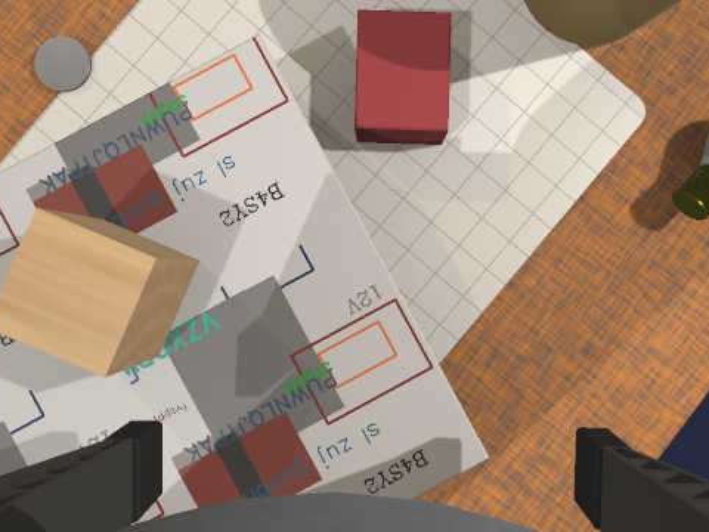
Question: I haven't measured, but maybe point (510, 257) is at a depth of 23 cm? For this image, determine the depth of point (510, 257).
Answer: 23.4 cm

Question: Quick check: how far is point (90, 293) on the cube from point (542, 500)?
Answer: 20 cm

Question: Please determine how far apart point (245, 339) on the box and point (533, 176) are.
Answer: 14 cm

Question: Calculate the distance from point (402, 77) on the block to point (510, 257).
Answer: 8.9 cm

